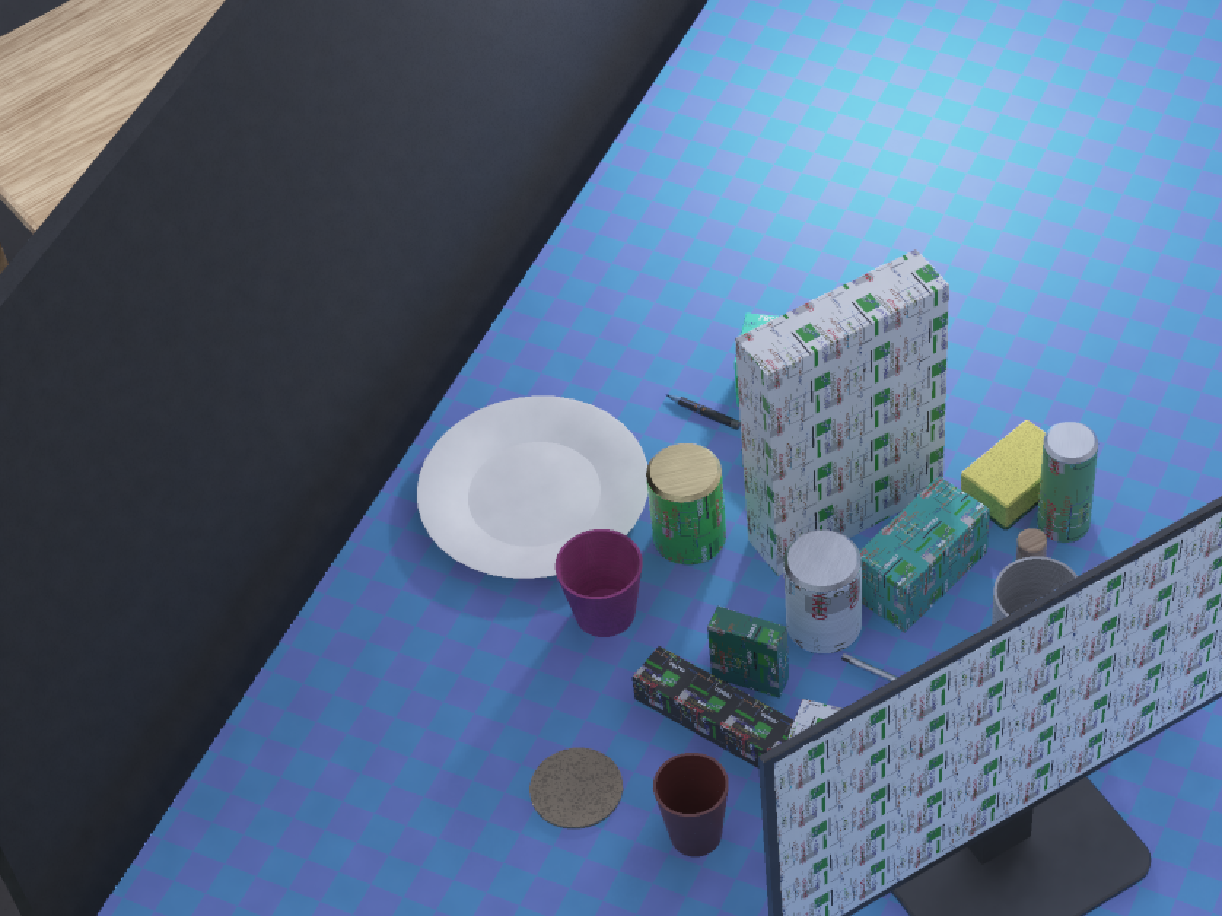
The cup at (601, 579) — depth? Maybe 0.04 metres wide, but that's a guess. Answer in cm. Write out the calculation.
Actual span ≈ 7.8 cm
Edges: (560, 583), (639, 583)
Apparent span = 639 - 560 = 79 px
Focal length ≈ 2690 px
Distance from the camera = focal length × actual span / apparent span = 2690 × 7.8 / 79 = 265.6 cm
